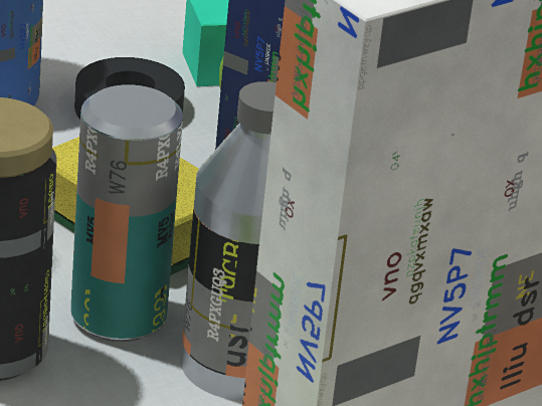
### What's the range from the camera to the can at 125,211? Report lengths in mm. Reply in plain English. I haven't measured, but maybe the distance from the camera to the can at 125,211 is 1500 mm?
It's roughly 1197 mm from the lens.

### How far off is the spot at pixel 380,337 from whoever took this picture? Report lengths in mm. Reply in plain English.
About 1054 mm.

